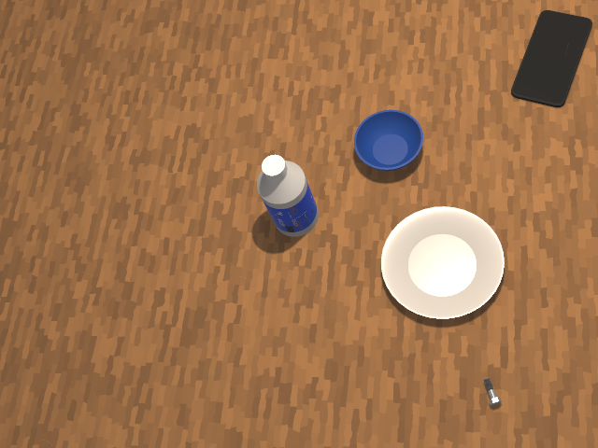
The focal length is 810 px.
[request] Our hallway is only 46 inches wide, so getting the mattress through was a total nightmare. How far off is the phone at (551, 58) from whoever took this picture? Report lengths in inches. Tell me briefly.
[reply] It's roughly 45.4 inches from the lens.
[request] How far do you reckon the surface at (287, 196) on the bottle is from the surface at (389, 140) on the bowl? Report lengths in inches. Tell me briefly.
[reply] Roughly 8.2 inches.
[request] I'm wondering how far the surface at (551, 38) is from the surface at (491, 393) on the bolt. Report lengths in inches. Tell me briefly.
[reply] My estimate is 20.8 inches.
